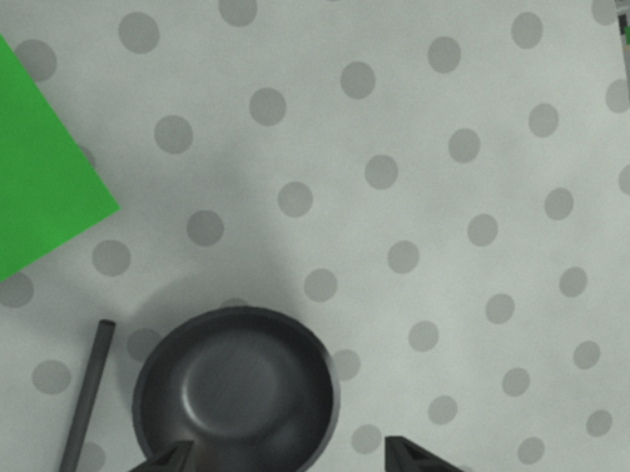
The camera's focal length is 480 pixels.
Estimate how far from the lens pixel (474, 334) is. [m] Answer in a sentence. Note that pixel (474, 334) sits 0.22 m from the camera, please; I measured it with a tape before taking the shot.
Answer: That's 0.22 m.
